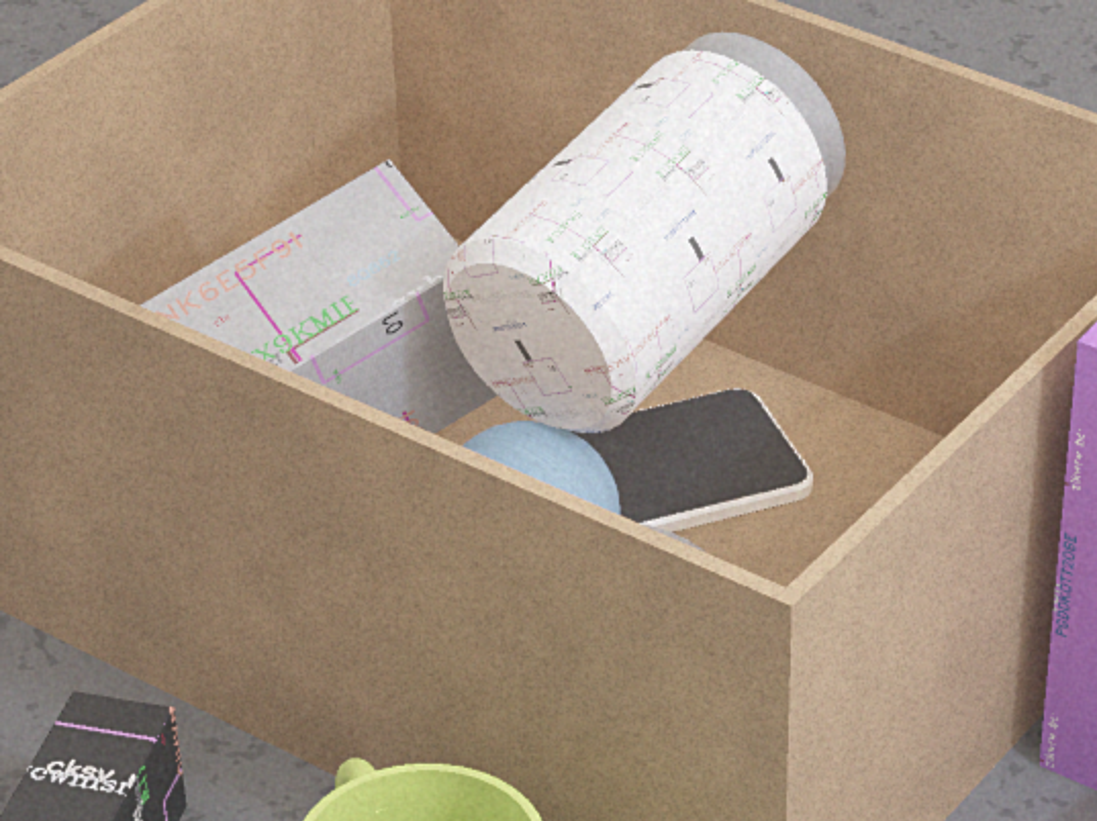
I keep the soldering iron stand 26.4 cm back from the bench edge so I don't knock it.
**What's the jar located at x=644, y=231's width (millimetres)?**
Approximately 80 mm

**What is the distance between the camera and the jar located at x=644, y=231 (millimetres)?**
Approximately 1163 mm

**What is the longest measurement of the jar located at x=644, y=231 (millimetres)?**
Approximately 162 mm

